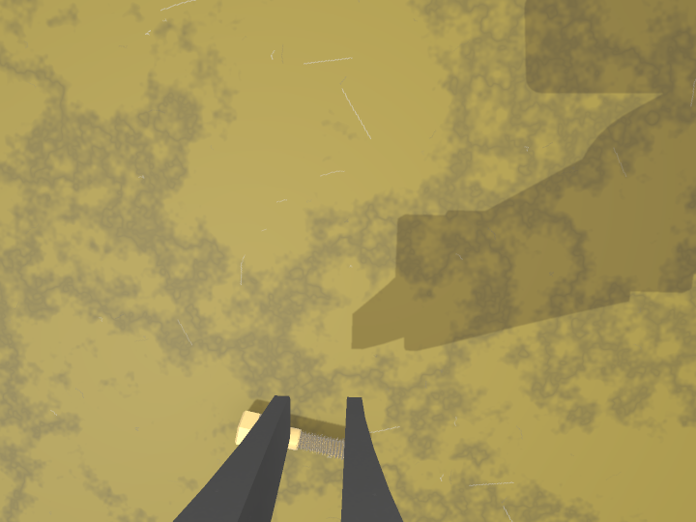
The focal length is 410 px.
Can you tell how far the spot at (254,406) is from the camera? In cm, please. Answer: 17
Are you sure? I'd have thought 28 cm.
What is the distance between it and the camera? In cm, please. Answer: 17
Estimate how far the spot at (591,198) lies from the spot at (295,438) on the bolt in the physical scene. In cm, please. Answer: 14
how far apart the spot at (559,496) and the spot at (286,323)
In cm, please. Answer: 13
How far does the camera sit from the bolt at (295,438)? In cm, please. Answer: 16
